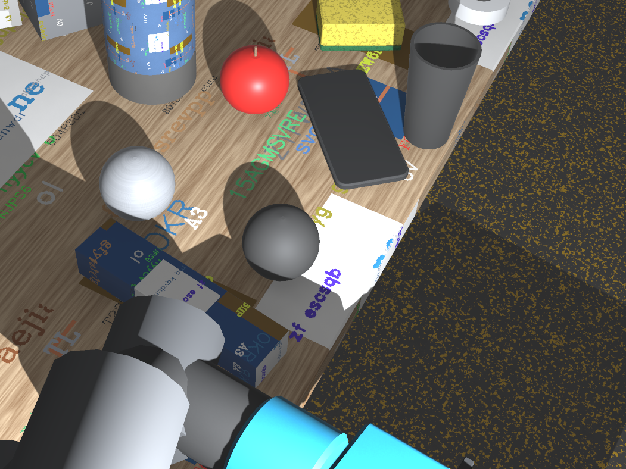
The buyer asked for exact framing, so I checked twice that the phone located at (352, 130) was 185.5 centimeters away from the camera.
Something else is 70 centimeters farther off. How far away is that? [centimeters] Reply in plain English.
That would be 255.5 centimeters.
